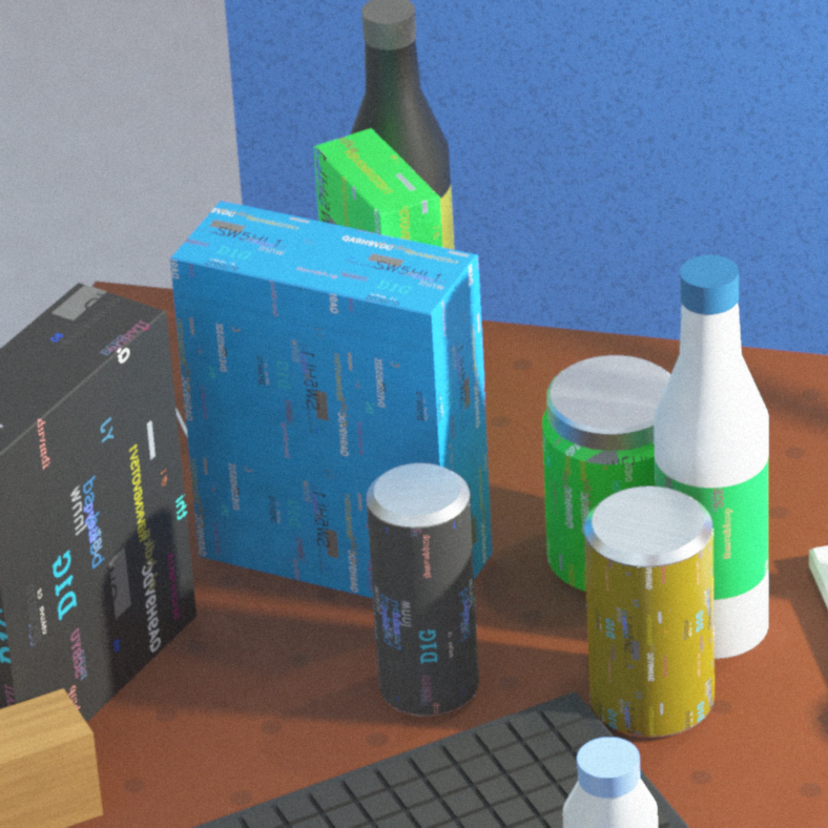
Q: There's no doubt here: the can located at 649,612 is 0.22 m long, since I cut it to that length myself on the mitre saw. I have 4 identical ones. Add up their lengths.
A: 0.88 m
